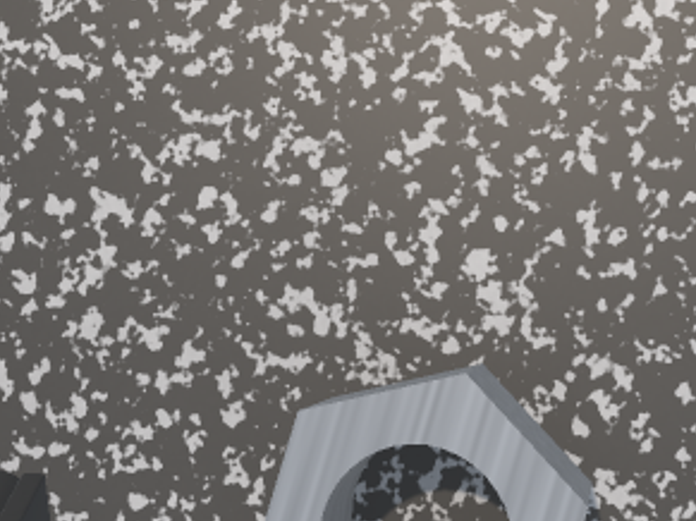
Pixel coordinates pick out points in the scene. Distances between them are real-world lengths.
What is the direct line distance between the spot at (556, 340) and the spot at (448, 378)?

I'd say 0.8 inches.

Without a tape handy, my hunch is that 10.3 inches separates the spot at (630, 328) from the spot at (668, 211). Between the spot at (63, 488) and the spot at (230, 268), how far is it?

Looks like 1.3 inches.

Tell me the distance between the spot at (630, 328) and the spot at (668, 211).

I get 0.6 inches.

